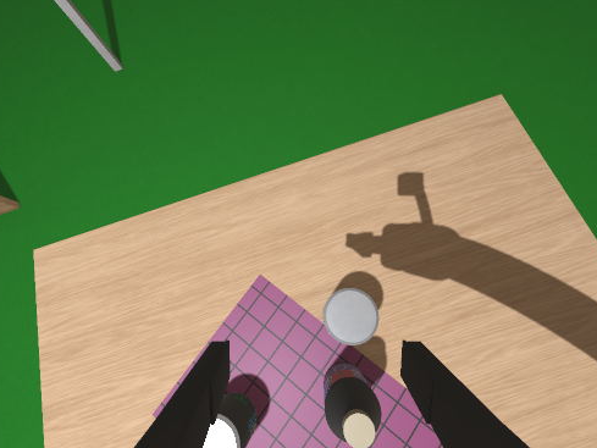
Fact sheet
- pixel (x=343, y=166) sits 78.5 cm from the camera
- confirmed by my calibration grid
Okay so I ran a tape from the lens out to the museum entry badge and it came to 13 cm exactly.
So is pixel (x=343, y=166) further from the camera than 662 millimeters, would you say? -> yes
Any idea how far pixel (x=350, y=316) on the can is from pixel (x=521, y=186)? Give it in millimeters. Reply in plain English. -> I get 556 millimeters.
